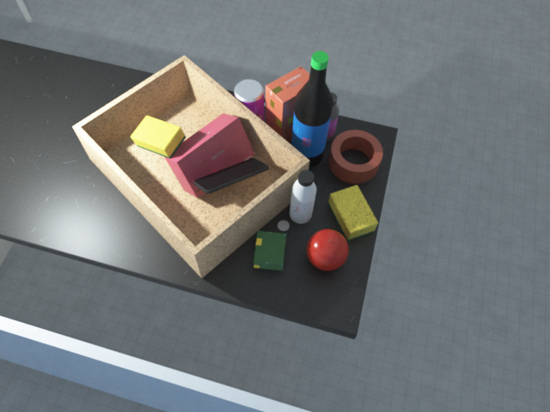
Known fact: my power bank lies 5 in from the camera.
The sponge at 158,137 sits 39 in from the camera.
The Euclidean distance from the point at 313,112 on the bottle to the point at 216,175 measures 9 in.
